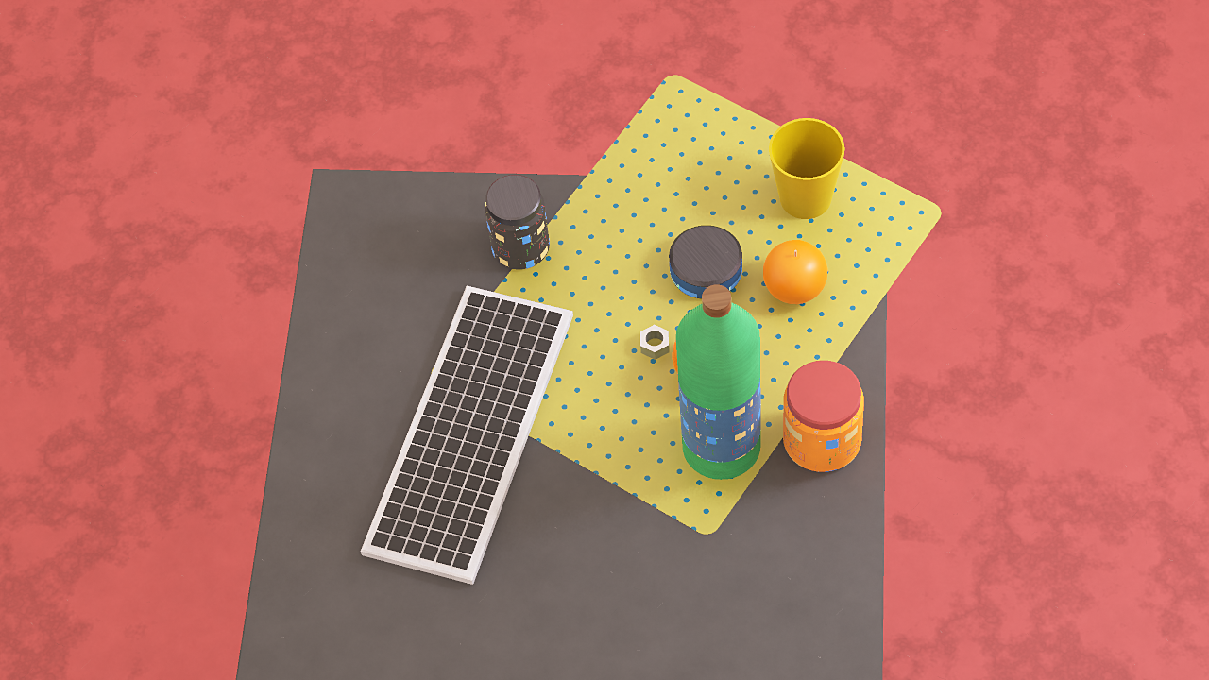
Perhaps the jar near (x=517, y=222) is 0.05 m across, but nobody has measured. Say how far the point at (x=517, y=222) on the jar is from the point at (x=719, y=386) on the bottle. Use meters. 0.38
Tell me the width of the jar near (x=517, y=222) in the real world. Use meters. 0.07
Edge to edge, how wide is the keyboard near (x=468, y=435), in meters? 0.13
